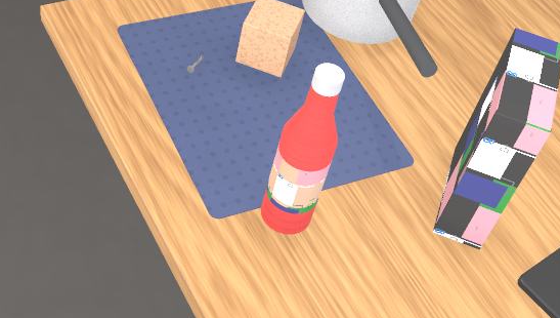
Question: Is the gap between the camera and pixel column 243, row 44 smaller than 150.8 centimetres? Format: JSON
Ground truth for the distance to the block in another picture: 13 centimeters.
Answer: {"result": true}

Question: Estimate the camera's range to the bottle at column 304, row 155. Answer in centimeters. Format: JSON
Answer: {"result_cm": 94.2}

